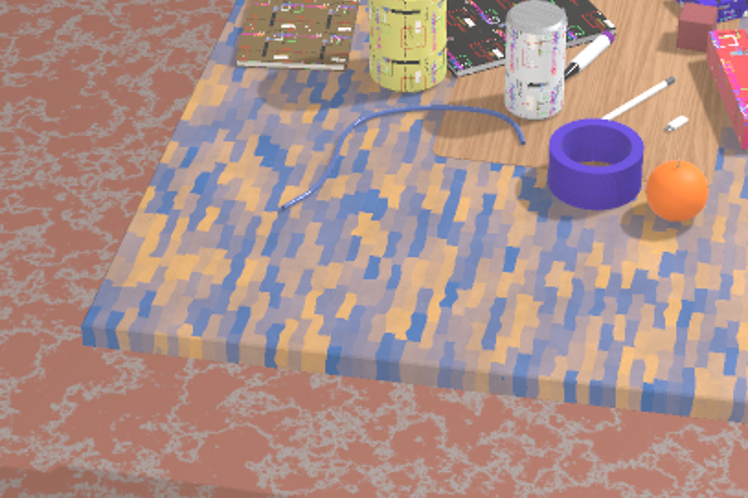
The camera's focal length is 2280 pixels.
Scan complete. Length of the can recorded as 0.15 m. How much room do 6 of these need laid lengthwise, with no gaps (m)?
That would be 0.9 m.
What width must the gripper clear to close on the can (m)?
Edge to edge, the can spans 0.07 m.
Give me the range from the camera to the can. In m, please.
The depth at the can is 2.79 m.
